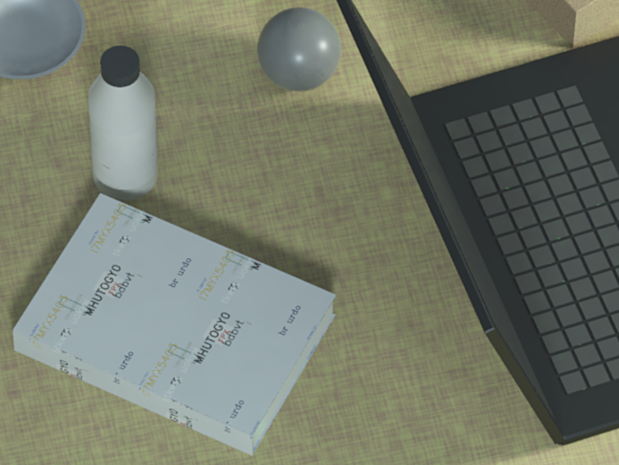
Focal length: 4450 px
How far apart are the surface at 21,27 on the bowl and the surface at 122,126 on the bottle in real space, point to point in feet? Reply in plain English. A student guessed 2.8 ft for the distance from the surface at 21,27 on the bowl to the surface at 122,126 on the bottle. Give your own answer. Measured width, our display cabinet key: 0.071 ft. The segment joining the surface at 21,27 on the bowl and the surface at 122,126 on the bottle has a length of 0.7 ft.
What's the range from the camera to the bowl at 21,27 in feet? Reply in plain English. The bowl at 21,27 is at a depth of 11.7 ft.
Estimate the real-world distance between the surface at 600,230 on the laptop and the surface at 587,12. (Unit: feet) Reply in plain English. A string stretched from the surface at 600,230 on the laptop to the surface at 587,12 would measure 0.6 ft.
